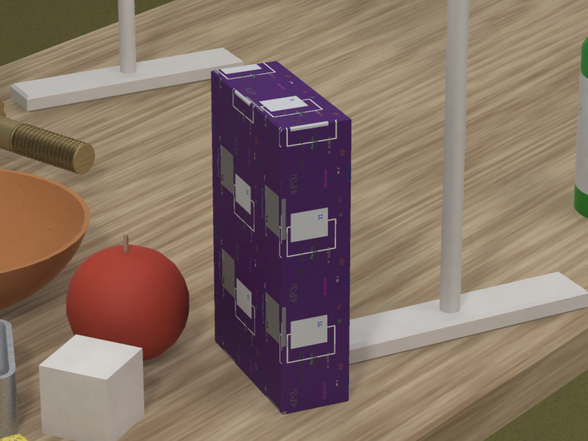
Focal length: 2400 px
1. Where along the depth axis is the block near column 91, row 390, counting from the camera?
about 116.3 centimeters
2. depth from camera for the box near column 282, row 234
about 116.3 centimeters
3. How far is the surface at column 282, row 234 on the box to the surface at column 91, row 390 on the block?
about 11.9 centimeters
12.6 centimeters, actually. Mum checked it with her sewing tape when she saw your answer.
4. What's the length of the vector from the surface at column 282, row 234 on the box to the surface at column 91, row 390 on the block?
12.6 centimeters
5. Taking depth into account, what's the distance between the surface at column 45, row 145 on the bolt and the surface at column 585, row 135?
about 34.5 centimeters
